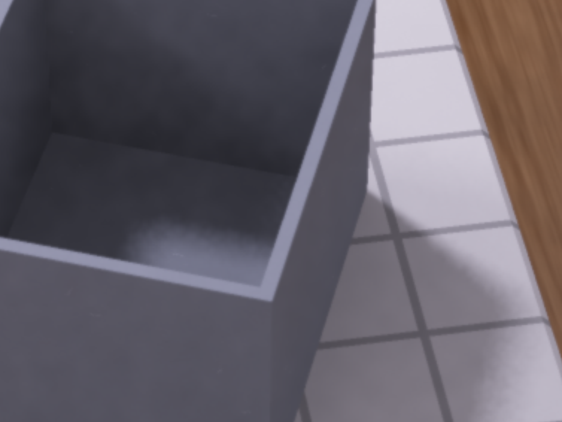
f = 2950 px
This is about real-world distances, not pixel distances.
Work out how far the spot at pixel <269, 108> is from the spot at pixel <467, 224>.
5.6 centimeters
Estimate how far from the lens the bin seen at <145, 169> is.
71.9 centimeters
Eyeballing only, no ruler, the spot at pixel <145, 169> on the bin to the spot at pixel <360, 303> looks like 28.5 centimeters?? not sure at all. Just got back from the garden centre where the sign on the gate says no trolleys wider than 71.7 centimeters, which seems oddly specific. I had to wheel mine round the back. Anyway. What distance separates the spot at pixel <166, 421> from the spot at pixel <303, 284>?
4.2 centimeters
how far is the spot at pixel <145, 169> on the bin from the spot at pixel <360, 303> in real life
6.6 centimeters
